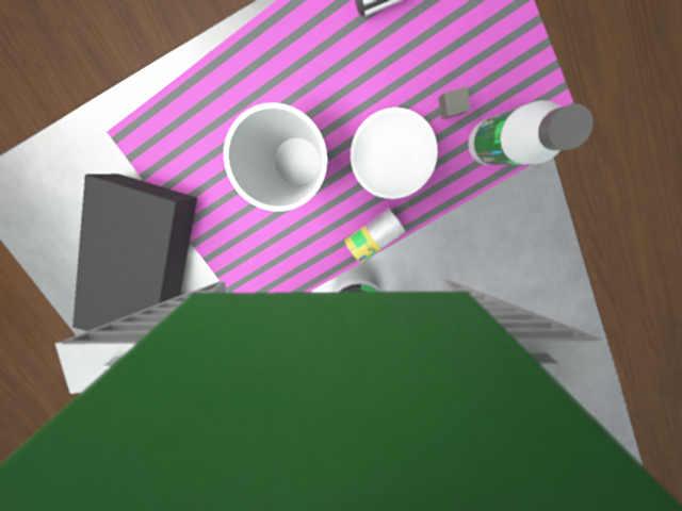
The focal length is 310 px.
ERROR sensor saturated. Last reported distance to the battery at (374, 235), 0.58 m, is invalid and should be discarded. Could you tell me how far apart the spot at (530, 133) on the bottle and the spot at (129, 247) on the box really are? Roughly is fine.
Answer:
0.39 m
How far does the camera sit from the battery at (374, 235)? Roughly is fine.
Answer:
The battery at (374, 235) sits about 0.34 m away.
